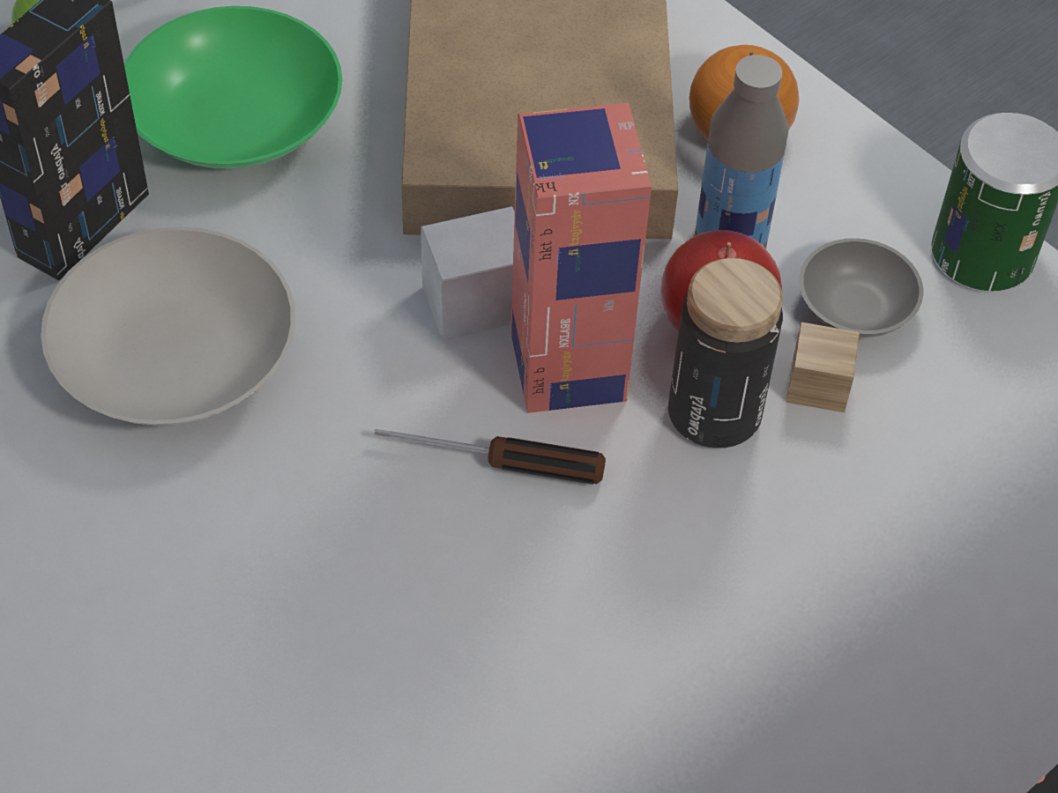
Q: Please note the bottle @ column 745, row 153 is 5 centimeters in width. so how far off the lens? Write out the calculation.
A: True span = 5.0 cm (from the question)
Endpoints: (708, 141), (783, 155)
Apparent span = sqrt((783 - 708)**2 + (155 - 141)**2) = 76 px
Focal length ~ 1950 px
Distance = focal length * true span / apparent span = 1950 * 5.0 / 76 = 128.3 cm
